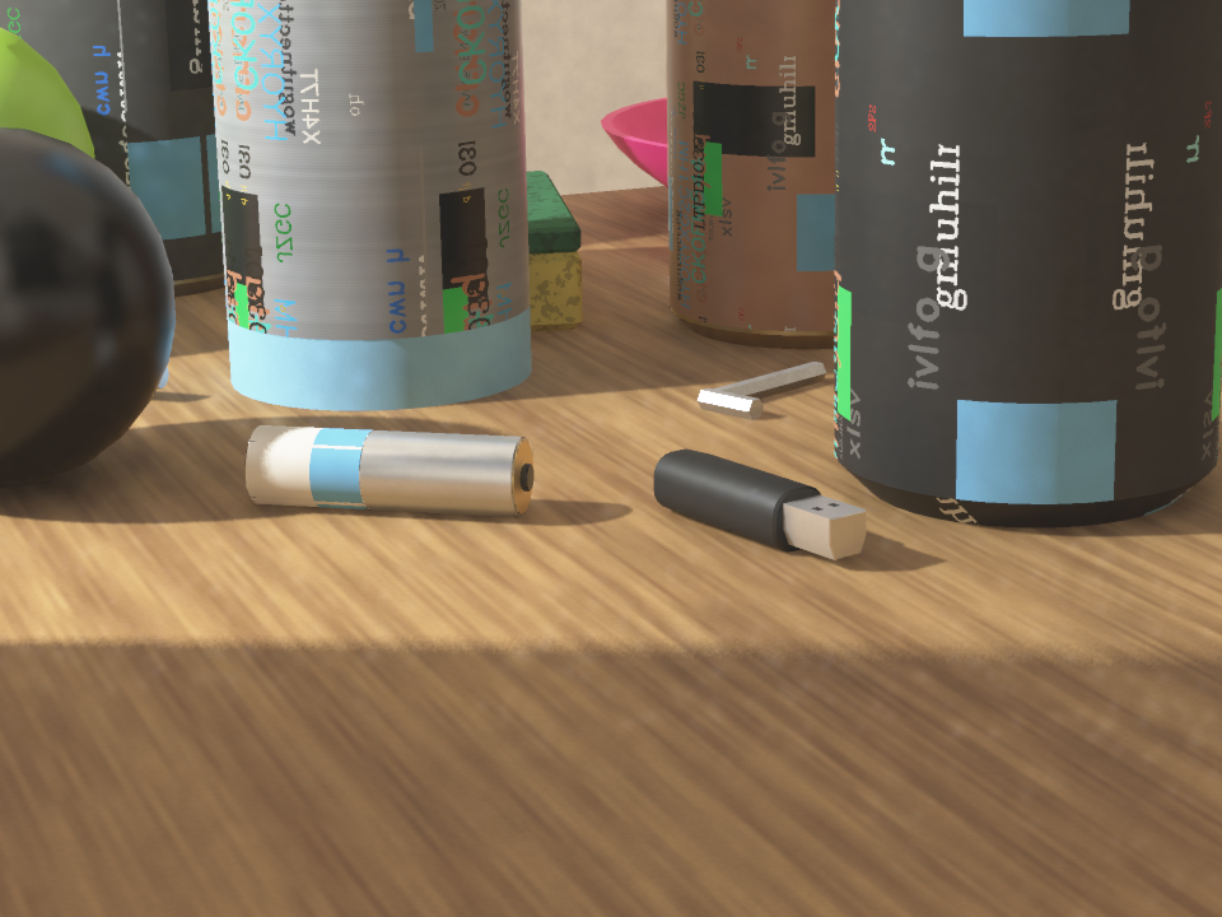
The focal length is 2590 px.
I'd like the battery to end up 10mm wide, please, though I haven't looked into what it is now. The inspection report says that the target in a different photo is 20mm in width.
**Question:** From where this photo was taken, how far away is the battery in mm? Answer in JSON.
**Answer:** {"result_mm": 455}

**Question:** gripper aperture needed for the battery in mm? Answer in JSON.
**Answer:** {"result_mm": 14}

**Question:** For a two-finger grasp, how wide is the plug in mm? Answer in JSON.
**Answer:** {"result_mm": 11}

